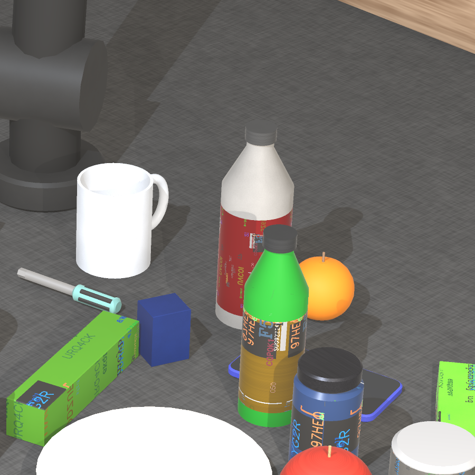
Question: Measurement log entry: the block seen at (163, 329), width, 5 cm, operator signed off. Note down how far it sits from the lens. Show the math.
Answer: Real span = 5.0 cm, as given
Edges: (139, 330), (190, 328)
Apparent span = √((190 − 139)² + (330 − 328)²) = 51 px
Focal length ≈ 2240 px
Distance = focal length × real span ÷ apparent span = 2240 × 5.0 ÷ 51 = 219.6 cm
